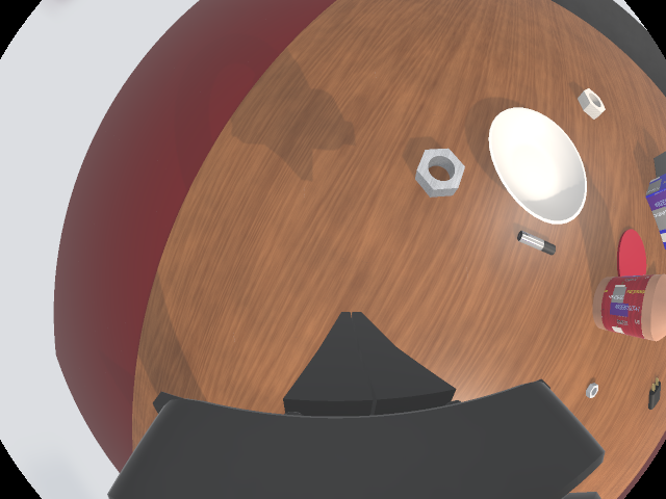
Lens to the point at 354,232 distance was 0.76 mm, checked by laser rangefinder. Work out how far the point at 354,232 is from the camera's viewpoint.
I think there's been a mix-up: it looks like 214 mm, not 0.76 mm.
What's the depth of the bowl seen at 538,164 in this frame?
~171 mm
